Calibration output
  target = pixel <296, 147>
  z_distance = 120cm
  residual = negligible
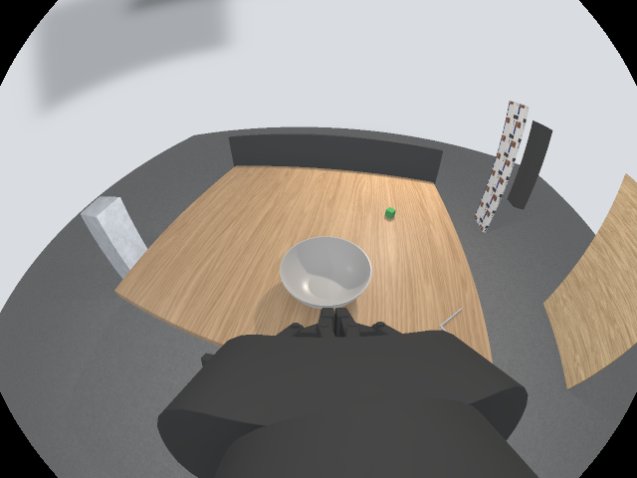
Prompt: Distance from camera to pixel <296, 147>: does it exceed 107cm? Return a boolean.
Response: true

